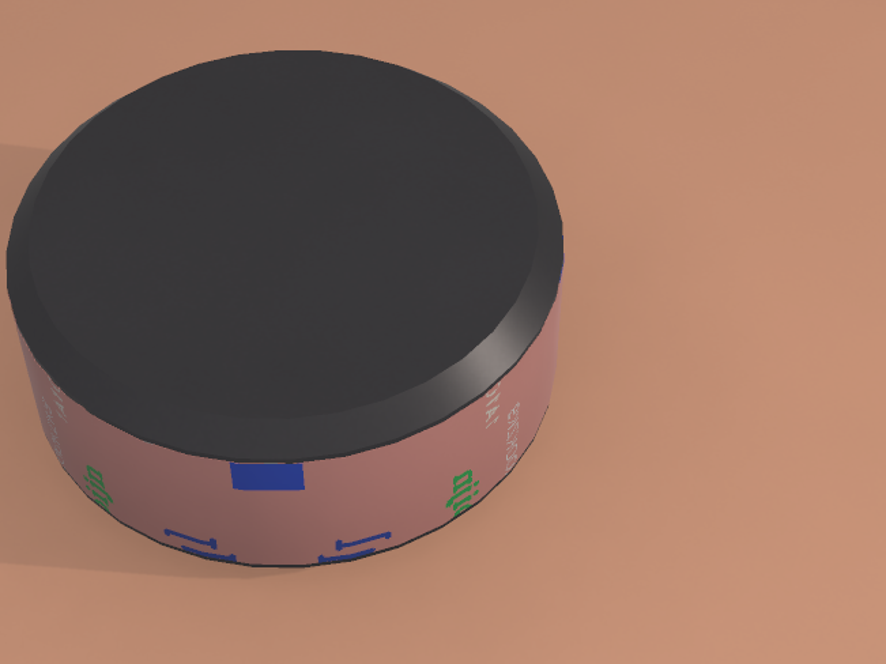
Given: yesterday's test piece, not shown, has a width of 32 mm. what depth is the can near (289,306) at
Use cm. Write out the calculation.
Real size ≈ 8.1 cm
Endpoints: (12, 308), (560, 308)
Size in the image = 560 − 12 = 548 px
Focal length ≈ 1920 px
Depth = focal length × real size ÷ size in the image = 1920 × 8.1 ÷ 548 = 28.4 cm
